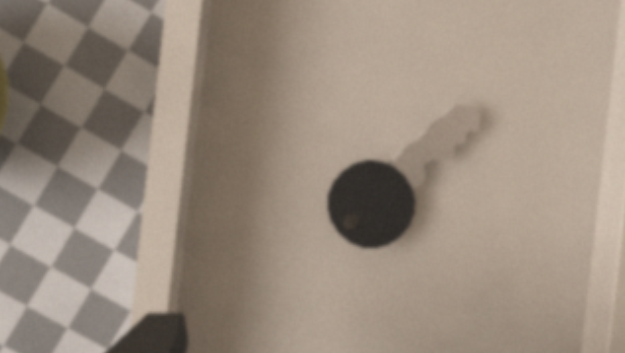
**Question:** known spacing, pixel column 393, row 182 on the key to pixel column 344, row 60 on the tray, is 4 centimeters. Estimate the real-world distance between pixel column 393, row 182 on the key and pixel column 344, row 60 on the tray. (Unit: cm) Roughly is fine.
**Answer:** 4 centimeters.

